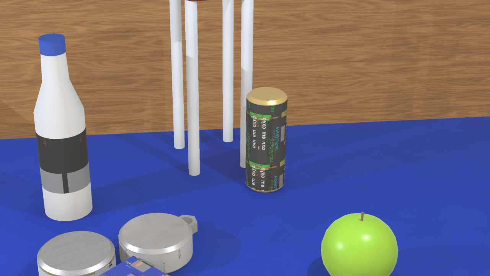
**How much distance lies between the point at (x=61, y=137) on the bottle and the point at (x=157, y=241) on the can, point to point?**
17.5 centimeters.

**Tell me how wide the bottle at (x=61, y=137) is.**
5.8 centimeters.

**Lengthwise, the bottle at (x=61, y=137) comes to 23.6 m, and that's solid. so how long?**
That 23.6 m doesn't fit this picture. I'd estimate 23.6 centimeters.

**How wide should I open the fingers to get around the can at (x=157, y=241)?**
8.7 centimeters.

